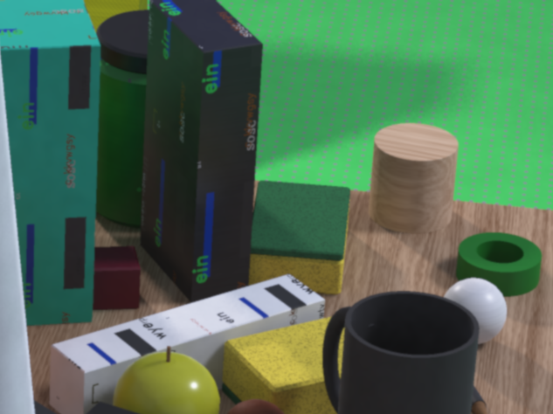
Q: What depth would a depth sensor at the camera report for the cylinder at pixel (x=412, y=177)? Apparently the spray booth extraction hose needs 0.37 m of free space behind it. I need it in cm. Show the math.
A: Real size ≈ 5.8 cm
Edges: (371, 174), (454, 181)
Size in pixels = √((454 - 371)² + (181 - 174)²) = 83 px
Focal length ≈ 3090 px
Distance from the camera = focal length · real size / size in pixels = 3090 · 5.8 / 83 = 215.9 cm
